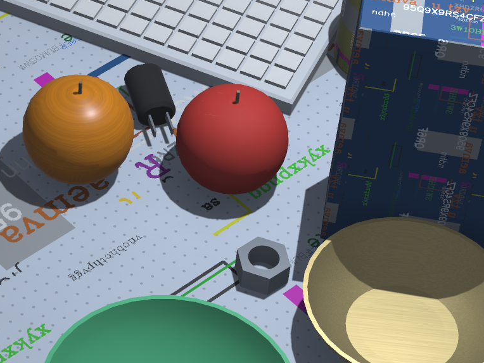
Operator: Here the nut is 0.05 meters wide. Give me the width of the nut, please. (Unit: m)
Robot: 0.05 meters
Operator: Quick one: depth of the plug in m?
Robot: 2.02 meters
